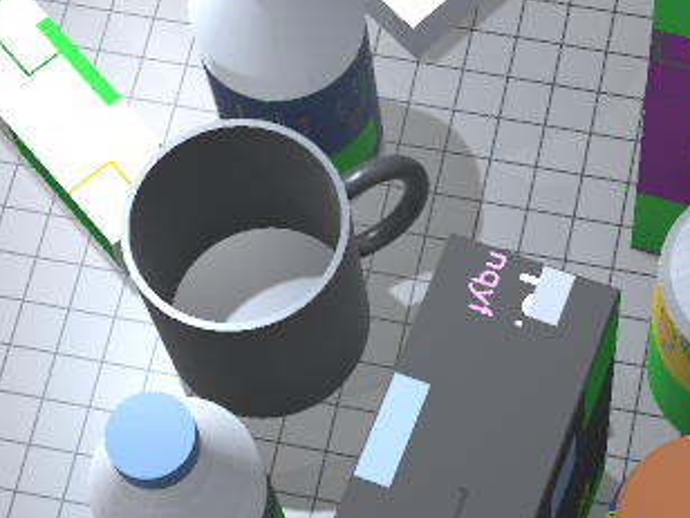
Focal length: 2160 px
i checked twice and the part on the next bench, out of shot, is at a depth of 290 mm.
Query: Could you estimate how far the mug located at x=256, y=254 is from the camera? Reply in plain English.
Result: Maybe 915 mm.
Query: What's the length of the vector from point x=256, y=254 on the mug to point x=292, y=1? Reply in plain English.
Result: ~162 mm
